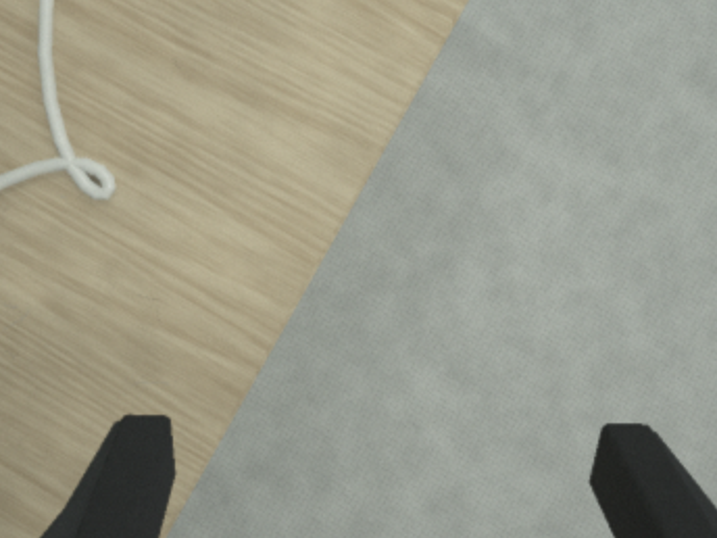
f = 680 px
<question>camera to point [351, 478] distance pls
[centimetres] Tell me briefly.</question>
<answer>It's roughly 116.4 centimeters from the lens.</answer>
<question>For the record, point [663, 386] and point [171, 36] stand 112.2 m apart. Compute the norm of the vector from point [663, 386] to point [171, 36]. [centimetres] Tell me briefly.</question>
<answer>I think there's been a mix-up: it looks like 112.2 centimeters, not 112.2 m.</answer>
